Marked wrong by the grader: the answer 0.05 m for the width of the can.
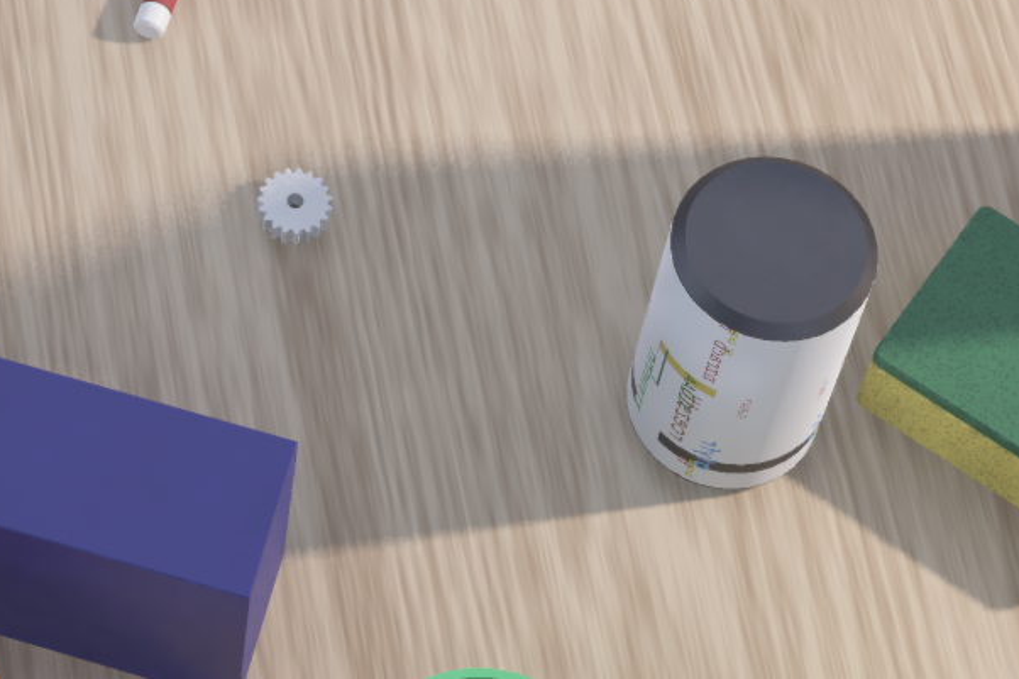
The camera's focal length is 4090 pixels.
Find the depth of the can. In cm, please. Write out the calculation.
Actual span ≈ 6.4 cm
Endpoints: (654, 291), (845, 355)
Apparent span = √((845 - 654)² + (355 - 291)²) = 201 px
Distance from the camera = focal length × actual span / apparent span = 4090 × 6.4 / 201 = 130.2 cm
